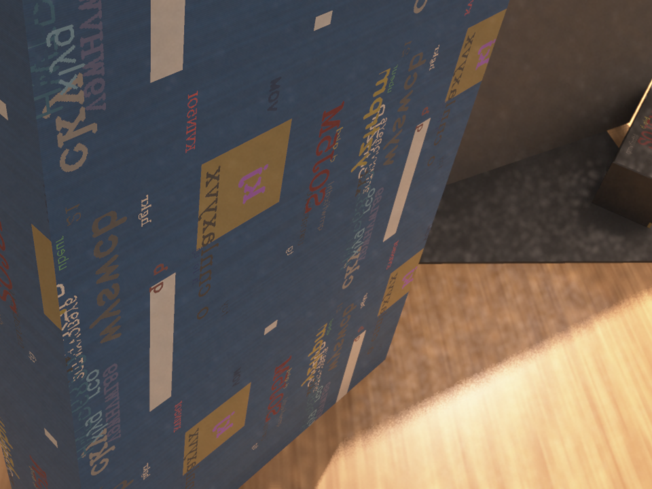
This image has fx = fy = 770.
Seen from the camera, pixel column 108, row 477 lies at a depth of 25 cm.
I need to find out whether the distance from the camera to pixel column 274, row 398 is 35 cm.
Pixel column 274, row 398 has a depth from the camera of 33 cm.
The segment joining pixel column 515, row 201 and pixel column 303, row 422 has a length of 26 cm.
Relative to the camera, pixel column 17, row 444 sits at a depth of 27 cm.
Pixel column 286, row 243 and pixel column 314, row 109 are 5 cm apart.
